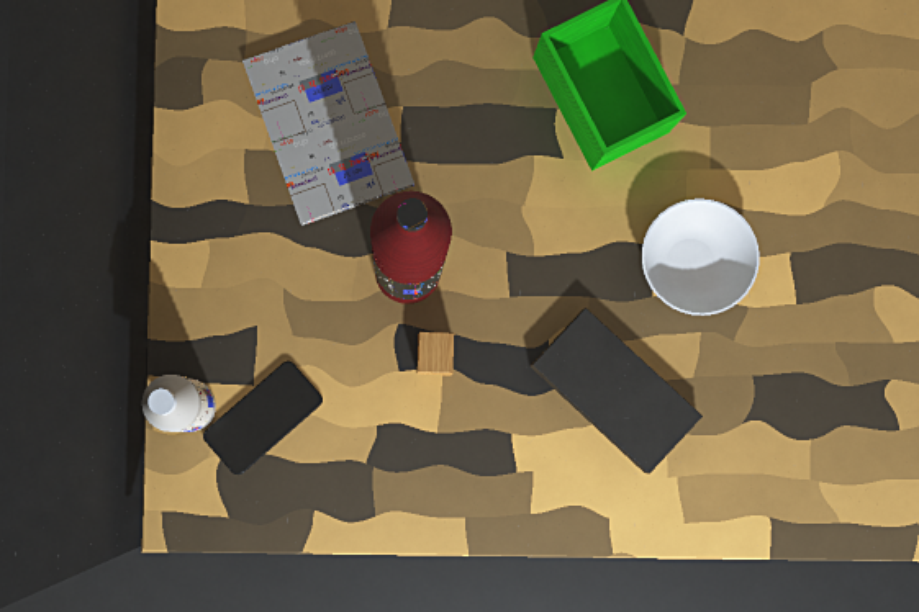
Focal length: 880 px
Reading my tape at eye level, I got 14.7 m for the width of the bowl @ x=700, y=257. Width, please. About 14.7 centimetres, going by the photo. Is 14.7 m a typo?
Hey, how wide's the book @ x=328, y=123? That'd be about 15.9 centimetres.
